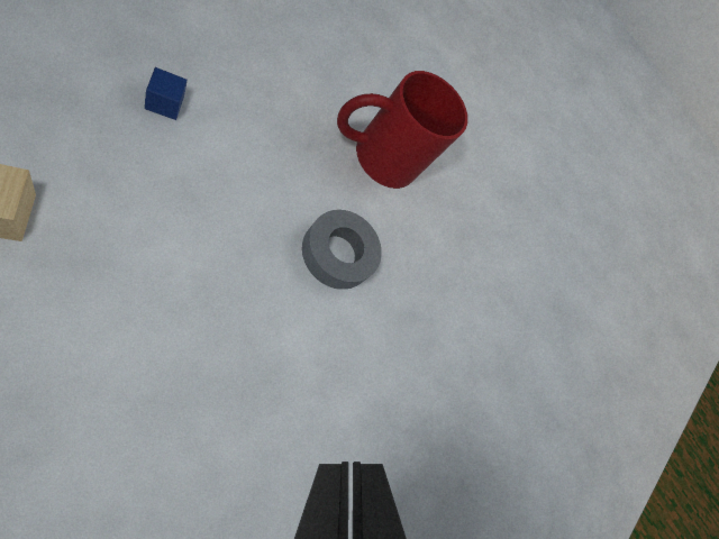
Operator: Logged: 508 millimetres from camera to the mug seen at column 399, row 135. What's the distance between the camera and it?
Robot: 508 millimetres
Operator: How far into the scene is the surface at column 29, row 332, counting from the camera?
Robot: 371 millimetres
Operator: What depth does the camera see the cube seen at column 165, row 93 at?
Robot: 460 millimetres
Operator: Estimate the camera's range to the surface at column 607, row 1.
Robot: 1029 millimetres
